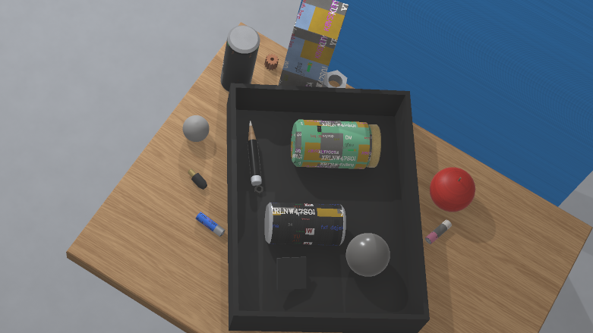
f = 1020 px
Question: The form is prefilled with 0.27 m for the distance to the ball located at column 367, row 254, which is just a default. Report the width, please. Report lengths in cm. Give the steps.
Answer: Distance ≈ 159.9 cm
Opposite edges: (346, 254), (389, 254)
Size in pixels = 389 − 346 = 43 px
Physical size = distance × size in pixels ÷ focal length = 159.9 × 43 ÷ 1020 = 6.7 cm
